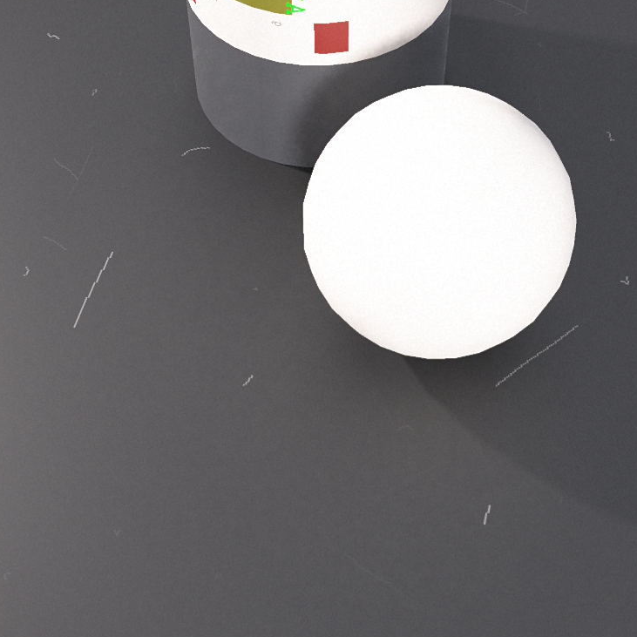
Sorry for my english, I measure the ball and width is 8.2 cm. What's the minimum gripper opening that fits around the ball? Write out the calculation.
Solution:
Real size = 8.2 cm (as stated)
So the width is 8.2 cm.
